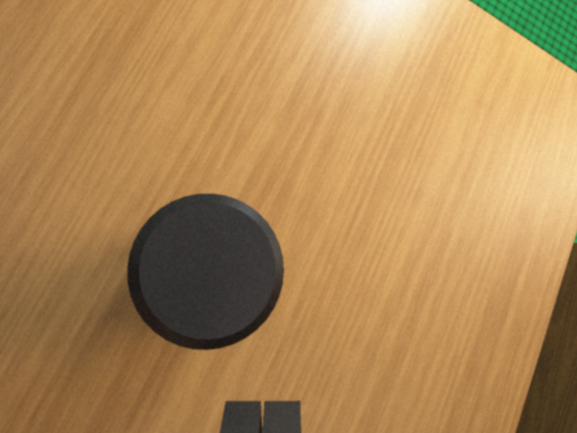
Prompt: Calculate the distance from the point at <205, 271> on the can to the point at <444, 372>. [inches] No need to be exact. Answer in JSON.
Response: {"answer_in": 9}

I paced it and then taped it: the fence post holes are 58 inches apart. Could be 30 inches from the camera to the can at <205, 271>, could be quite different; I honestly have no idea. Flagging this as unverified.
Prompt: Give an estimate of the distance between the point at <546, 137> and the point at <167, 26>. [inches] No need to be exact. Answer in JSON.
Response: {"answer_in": 12}

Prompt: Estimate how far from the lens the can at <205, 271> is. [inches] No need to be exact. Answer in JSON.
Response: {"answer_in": 6}

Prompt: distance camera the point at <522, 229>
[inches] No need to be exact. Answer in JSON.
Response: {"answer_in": 14}

